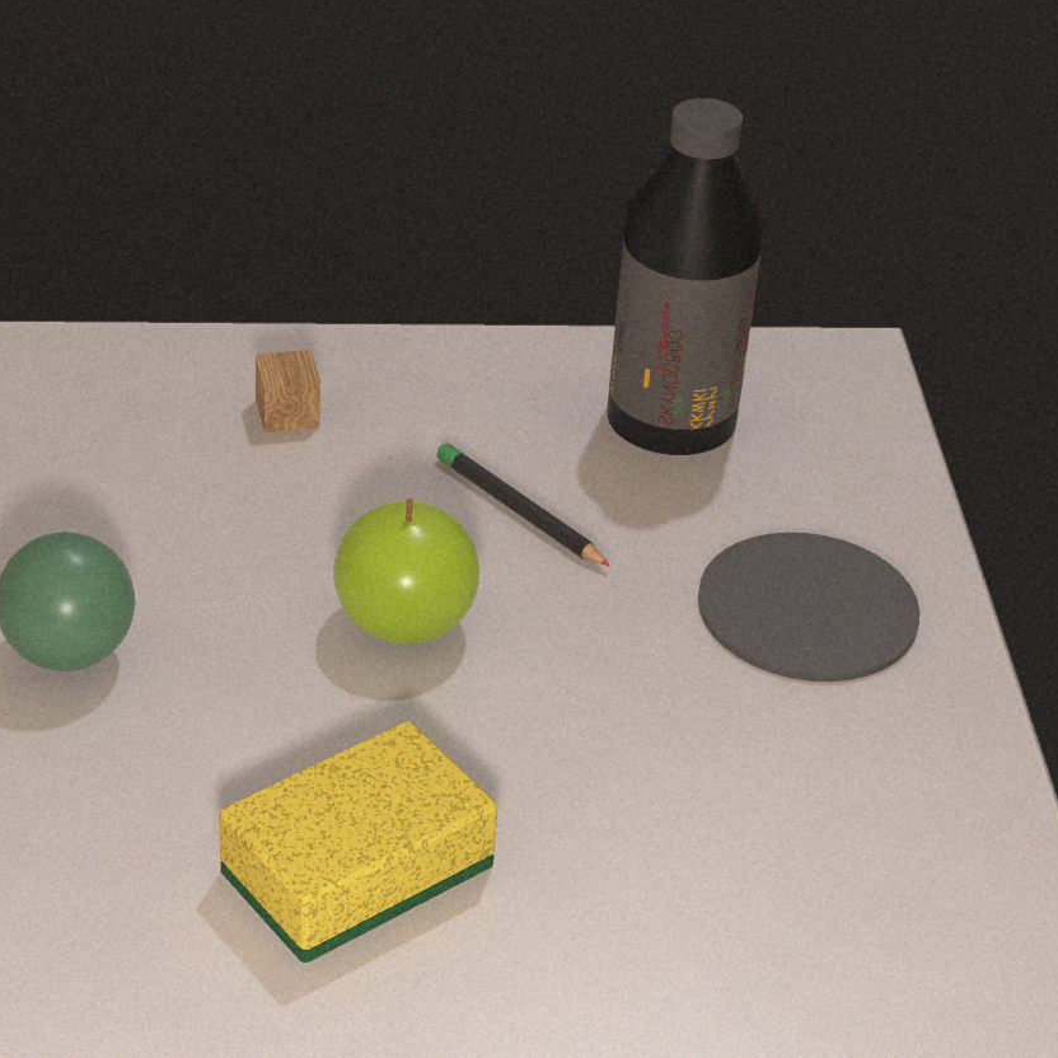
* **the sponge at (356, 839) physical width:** 6.4 centimeters
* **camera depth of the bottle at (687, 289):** 110.9 centimeters
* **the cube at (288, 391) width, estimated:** 2.9 centimeters
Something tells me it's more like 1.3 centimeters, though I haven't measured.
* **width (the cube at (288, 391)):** 2.9 centimeters
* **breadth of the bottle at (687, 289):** 6 centimeters
